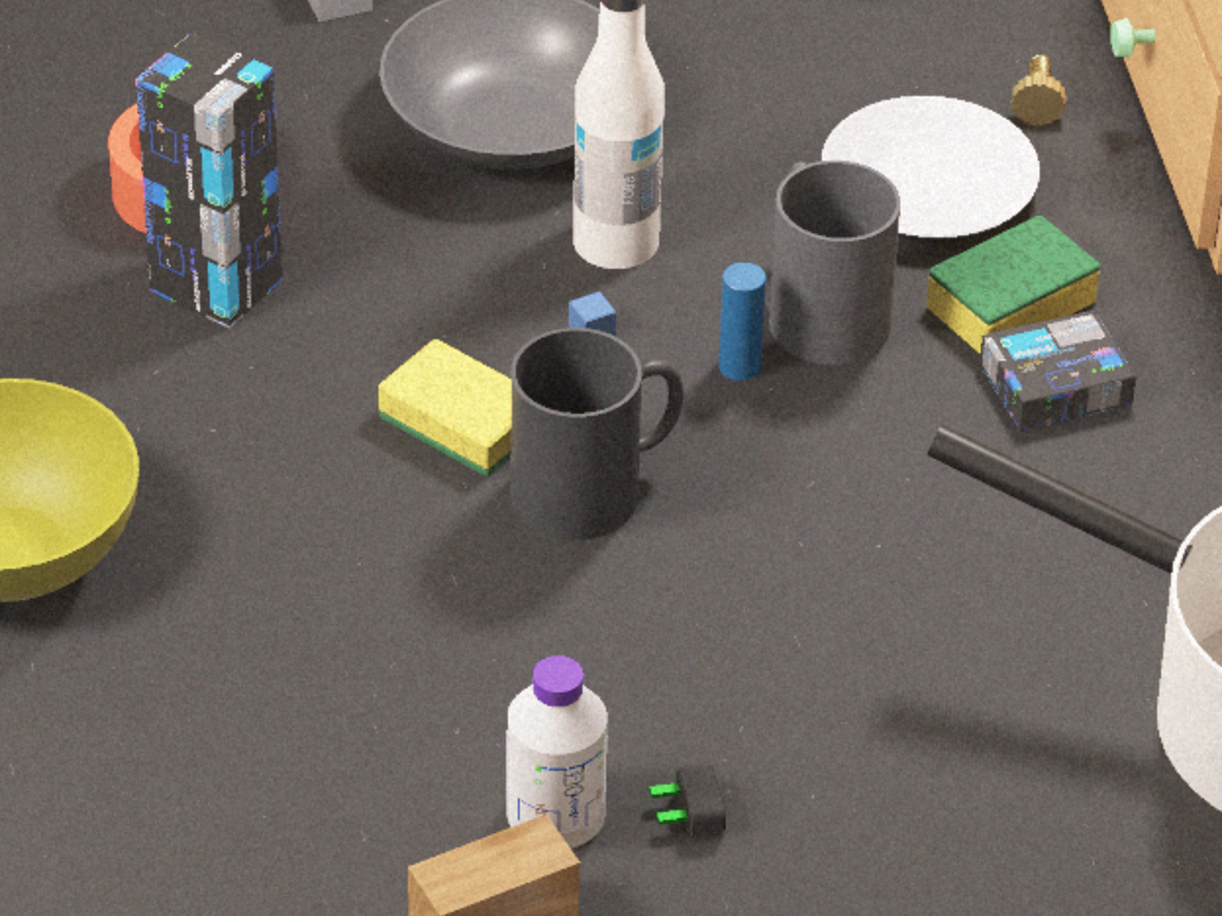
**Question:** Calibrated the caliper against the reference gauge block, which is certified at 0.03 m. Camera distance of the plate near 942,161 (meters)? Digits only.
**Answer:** 3.27

